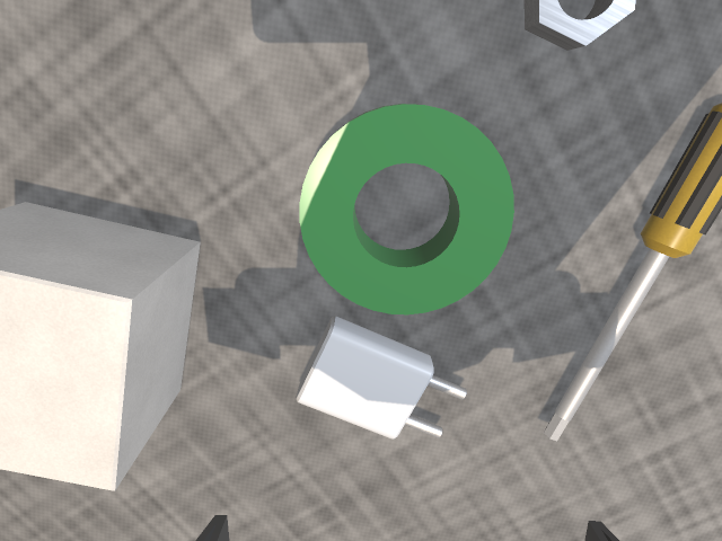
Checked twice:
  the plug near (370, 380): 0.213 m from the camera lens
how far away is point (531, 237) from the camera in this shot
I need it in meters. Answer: About 0.209 m
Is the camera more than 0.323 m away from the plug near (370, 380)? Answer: No
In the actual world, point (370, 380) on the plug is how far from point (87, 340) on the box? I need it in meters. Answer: About 0.112 m
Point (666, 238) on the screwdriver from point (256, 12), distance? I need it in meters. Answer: About 0.18 m
